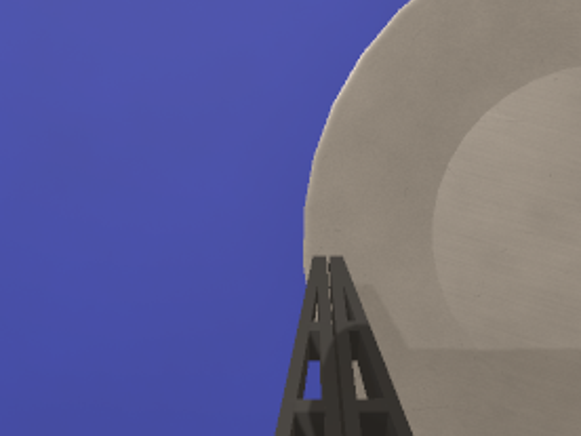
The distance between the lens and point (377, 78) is 17.8 cm.
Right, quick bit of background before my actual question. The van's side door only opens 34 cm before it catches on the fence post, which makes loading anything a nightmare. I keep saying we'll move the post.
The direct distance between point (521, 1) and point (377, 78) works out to 5.5 cm.
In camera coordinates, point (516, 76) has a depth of 18.8 cm.
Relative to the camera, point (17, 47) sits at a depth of 21.2 cm.
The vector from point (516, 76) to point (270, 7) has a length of 9.3 cm.
